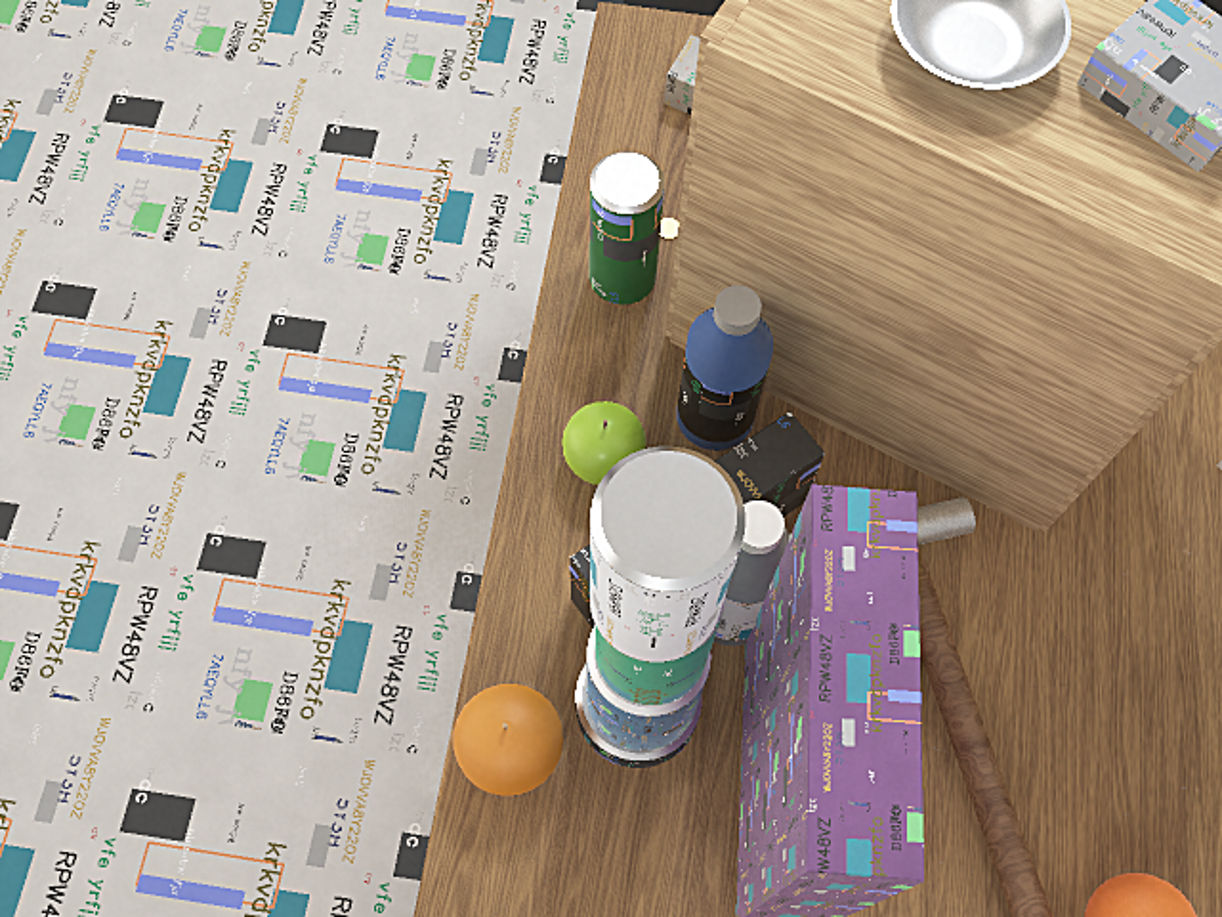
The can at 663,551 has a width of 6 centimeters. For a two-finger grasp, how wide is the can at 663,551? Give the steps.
Actual size ≈ 6.0 cm, as given
So the width is 6.0 cm.
